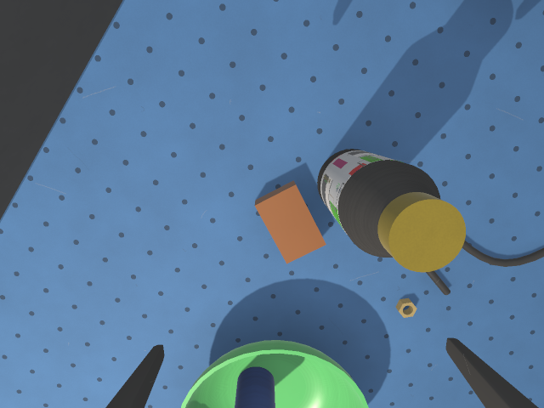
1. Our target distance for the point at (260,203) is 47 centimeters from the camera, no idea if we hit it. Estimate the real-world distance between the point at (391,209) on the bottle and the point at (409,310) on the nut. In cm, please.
17 centimeters
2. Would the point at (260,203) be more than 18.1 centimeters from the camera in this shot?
Yes
